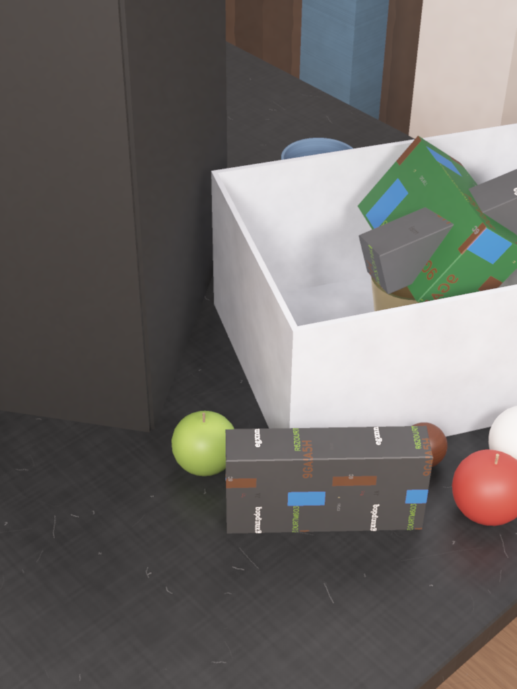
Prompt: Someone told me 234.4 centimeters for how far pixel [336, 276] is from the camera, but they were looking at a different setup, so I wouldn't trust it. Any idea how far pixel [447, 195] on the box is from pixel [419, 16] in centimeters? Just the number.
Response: 159.5

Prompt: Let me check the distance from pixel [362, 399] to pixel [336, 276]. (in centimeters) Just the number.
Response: 27.2

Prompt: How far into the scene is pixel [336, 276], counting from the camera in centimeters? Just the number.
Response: 128.3

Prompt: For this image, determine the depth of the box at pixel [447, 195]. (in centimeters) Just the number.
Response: 108.8

